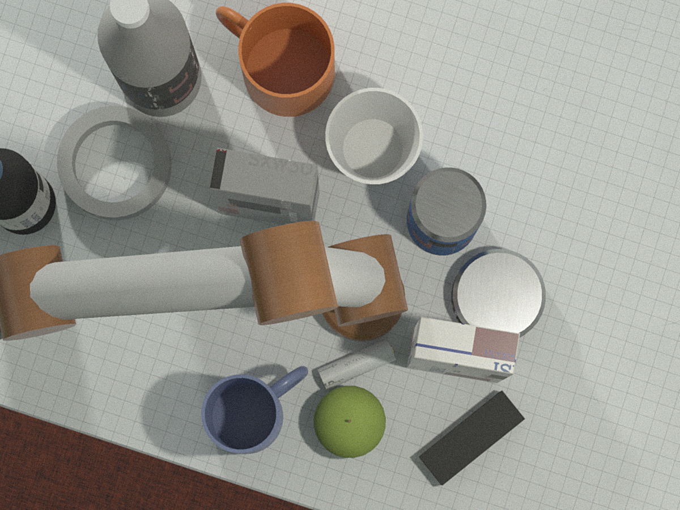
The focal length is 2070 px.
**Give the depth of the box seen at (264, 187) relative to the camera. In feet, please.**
5.7 ft

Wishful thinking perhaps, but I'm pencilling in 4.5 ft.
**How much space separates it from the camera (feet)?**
5.7 ft

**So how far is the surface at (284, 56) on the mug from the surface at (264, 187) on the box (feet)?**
0.7 ft

